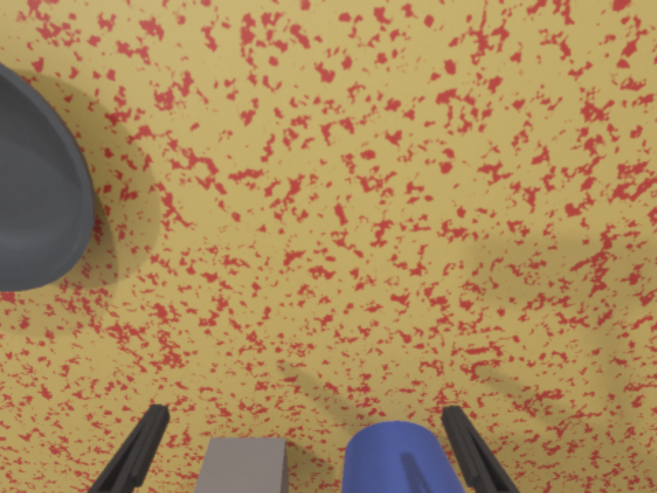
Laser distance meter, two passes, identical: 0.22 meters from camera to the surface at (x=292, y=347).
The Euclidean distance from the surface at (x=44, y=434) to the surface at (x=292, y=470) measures 0.19 meters.
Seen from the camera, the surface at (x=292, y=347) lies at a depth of 0.22 meters.
